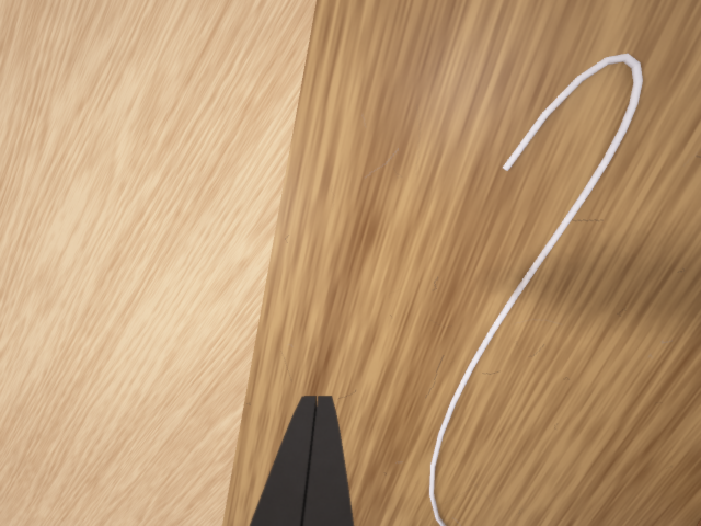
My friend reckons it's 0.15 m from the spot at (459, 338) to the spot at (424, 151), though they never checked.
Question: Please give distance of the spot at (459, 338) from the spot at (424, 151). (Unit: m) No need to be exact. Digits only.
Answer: 0.11

